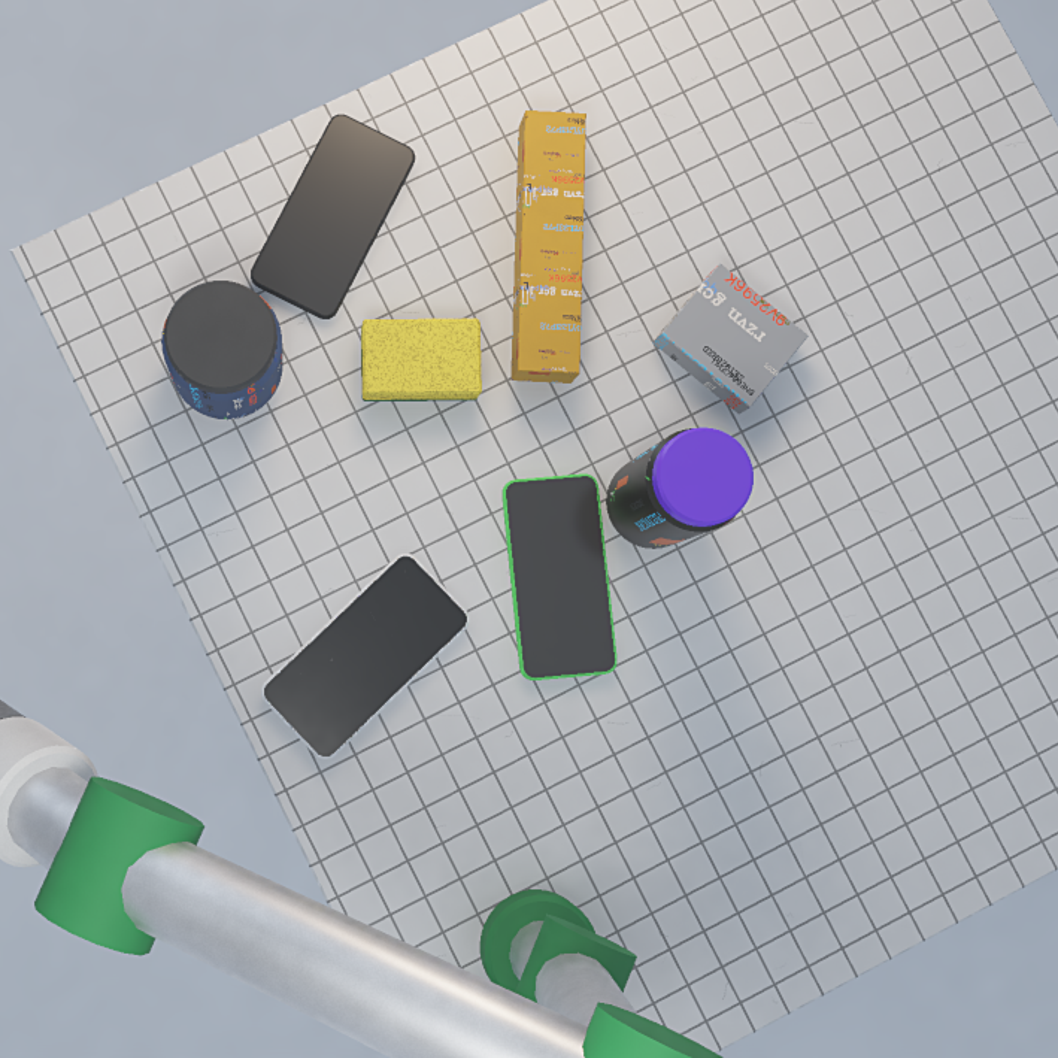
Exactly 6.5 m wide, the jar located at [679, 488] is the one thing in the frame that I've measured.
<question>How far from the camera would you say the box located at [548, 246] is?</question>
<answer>Approx. 107.8 centimetres.</answer>
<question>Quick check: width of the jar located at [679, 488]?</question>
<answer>About 6.5 centimetres, going by the photo. Is 6.5 m a typo?</answer>
